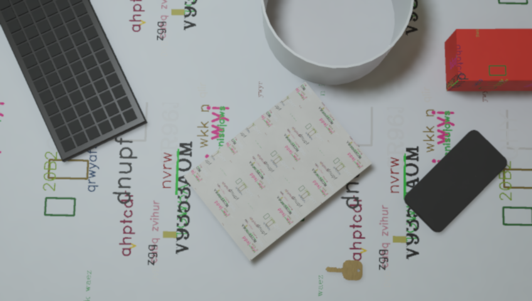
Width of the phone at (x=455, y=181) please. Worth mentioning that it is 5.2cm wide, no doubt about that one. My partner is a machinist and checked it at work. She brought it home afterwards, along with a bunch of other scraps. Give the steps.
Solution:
Real size = 5.2 cm, as given
No estimate is needed, so the answer is 5.2 cm.
